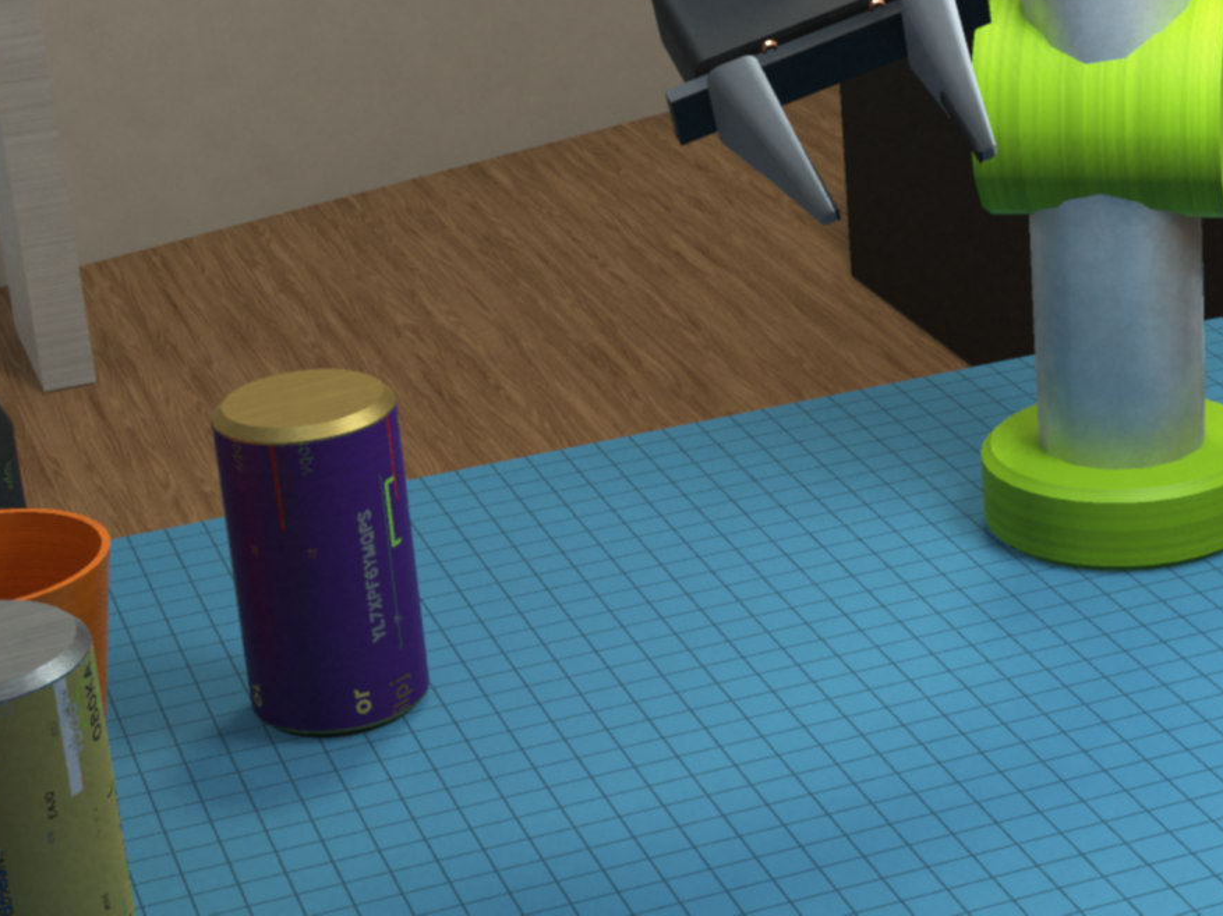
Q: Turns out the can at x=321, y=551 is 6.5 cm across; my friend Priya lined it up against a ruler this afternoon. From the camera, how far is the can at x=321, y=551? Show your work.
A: Real size ≈ 6.5 cm (your figure)
Endpoints: (231, 566), (412, 541)
Size in pixels = √((412 - 231)² + (566 - 541)²) = 183 px
Focal length ≈ 3090 px
Depth = focal length × real size / size in pixels = 3090 × 6.5 / 183 = 109.8 cm
